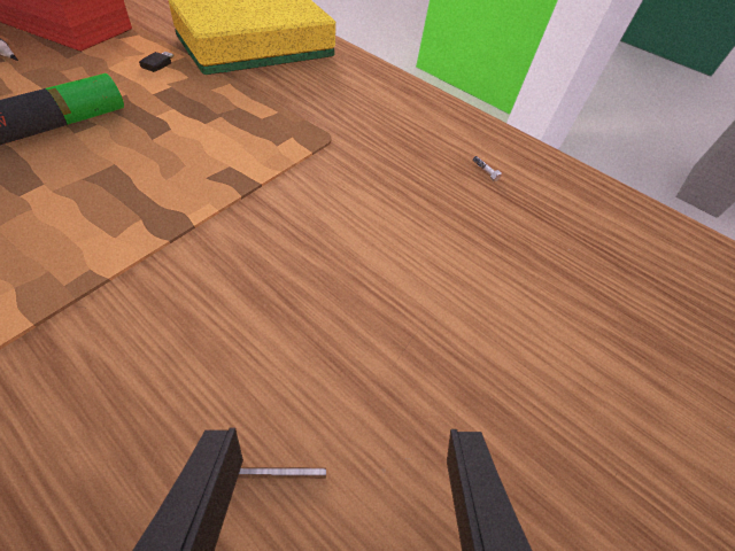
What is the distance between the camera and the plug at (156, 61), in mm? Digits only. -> 297
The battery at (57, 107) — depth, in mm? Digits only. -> 234
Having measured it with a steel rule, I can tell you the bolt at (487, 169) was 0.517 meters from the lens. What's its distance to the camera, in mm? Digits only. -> 517
